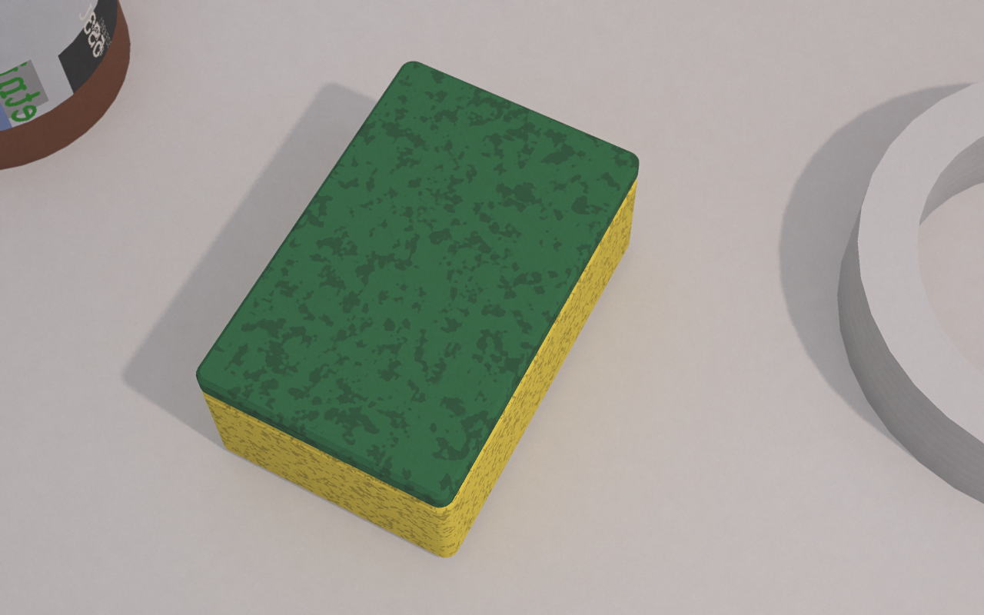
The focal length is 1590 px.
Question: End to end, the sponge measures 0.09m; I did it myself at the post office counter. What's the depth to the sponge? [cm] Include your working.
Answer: Actual size = 9.0 cm (your figure)
Edge pixels: (310, 490), (524, 107)
Apparent size = sqrt((524 - 310)^2 + (490 - 107)^2) = 439 px
Depth = focal length * actual size / apparent size = 1590 * 9.0 / 439 = 32.6 cm
